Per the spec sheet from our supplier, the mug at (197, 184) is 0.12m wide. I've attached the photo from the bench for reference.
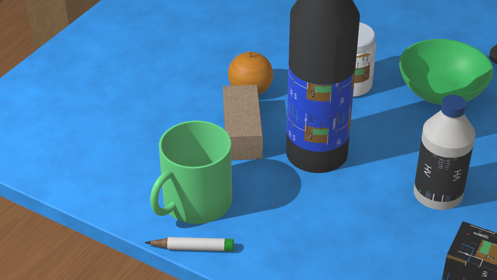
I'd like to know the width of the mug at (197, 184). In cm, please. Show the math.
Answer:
Physical span = 12.0 cm (given)
So the width is 12.0 cm.
